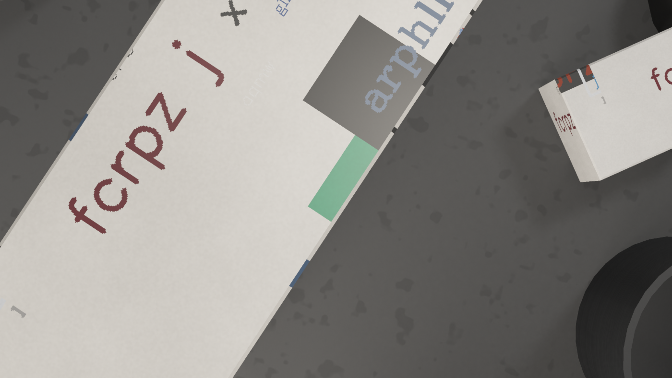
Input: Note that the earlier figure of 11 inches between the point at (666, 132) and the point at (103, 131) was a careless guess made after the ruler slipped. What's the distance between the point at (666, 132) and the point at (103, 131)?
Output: approximately 12.3 inches
